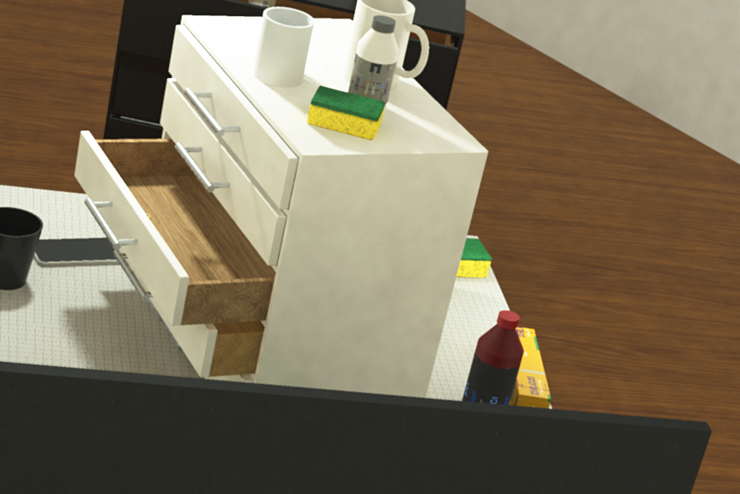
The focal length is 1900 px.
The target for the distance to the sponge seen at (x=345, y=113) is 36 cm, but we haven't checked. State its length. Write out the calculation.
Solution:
Depth ≈ 241.4 cm
Edges: (311, 103), (381, 122)
Size in pixels = √((381 − 311)² + (122 − 103)²) = 73 px
Actual size = depth × size in pixels ÷ focal length = 241.4 × 73 ÷ 1900 = 9.3 cm
